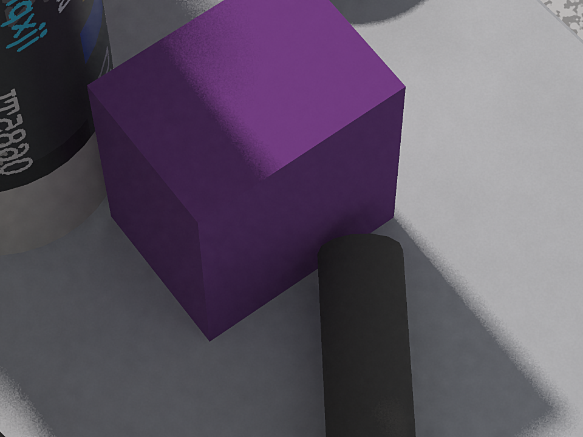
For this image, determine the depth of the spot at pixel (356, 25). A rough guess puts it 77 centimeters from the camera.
64.7 centimeters.
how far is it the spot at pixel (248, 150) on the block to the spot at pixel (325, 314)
6.6 centimeters.
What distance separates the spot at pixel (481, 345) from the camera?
59.7 centimeters.
